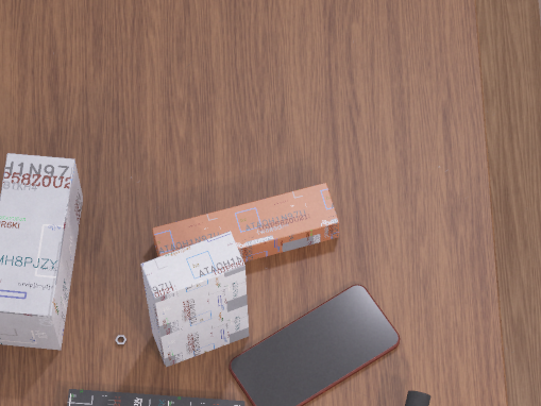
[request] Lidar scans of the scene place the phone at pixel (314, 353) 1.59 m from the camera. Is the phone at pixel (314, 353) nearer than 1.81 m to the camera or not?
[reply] yes
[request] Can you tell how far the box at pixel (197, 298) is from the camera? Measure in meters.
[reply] 1.5 m
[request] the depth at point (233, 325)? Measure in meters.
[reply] 1.57 m
